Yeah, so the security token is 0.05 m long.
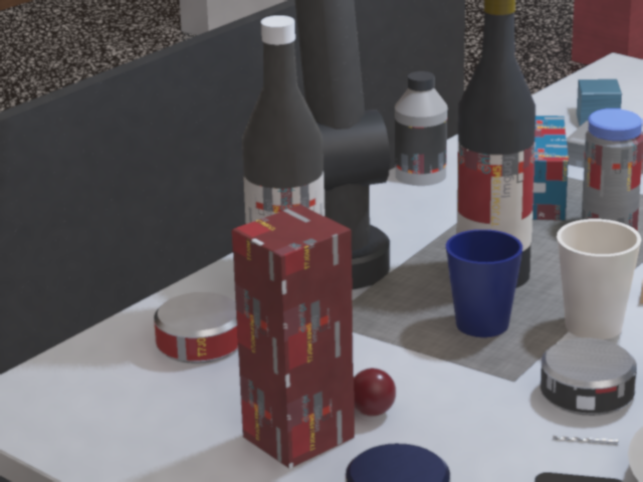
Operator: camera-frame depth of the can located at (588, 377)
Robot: 1.48 m
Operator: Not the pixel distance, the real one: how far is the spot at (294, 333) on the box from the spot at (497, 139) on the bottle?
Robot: 0.36 m
